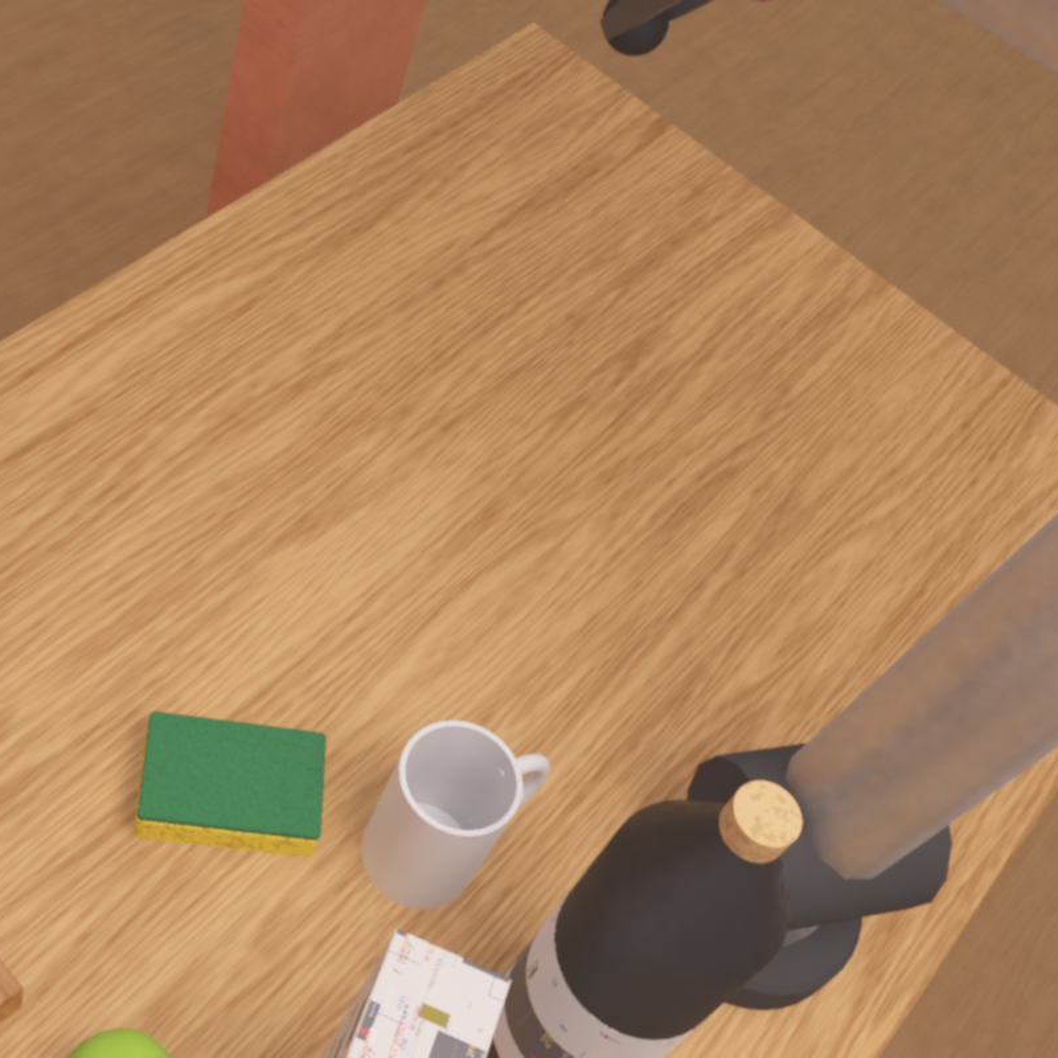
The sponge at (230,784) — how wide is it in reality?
7.2 cm
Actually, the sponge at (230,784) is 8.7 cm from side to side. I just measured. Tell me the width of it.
8.7 cm
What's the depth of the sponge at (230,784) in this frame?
112.8 cm
